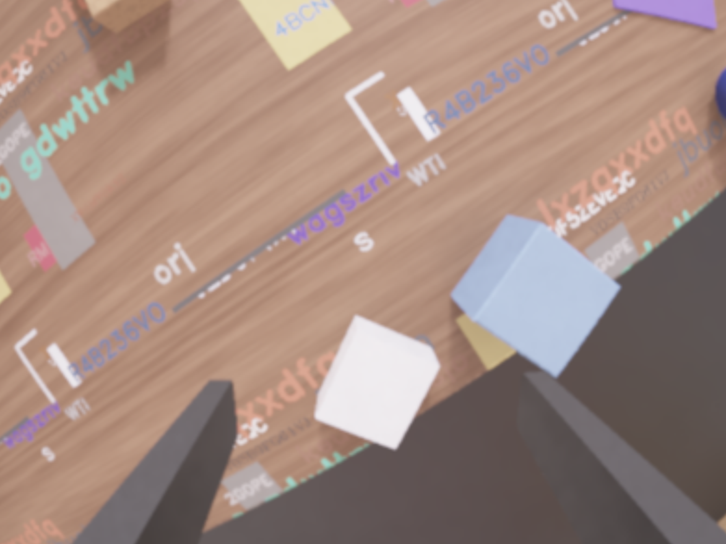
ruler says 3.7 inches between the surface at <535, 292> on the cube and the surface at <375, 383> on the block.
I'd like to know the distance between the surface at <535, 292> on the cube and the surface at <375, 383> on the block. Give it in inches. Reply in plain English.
Taking depth into account, the surface at <535, 292> on the cube and the surface at <375, 383> on the block are 3.7 inches apart.
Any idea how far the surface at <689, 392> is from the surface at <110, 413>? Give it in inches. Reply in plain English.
A string stretched from the surface at <689, 392> to the surface at <110, 413> would measure 69.6 inches.
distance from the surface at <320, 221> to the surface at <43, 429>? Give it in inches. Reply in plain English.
The distance from the surface at <320, 221> to the surface at <43, 429> is 9.6 inches.
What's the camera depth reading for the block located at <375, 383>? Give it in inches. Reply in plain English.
The depth of the block located at <375, 383> is 10.3 inches.
